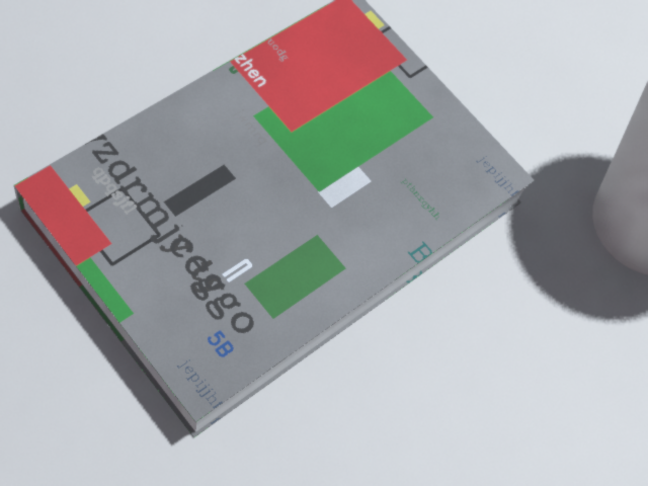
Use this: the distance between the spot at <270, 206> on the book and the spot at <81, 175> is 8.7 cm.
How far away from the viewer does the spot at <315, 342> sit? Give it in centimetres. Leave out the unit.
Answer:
51.9
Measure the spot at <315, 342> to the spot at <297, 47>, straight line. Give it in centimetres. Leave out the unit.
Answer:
15.1
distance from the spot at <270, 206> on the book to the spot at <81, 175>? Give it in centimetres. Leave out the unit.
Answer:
8.7
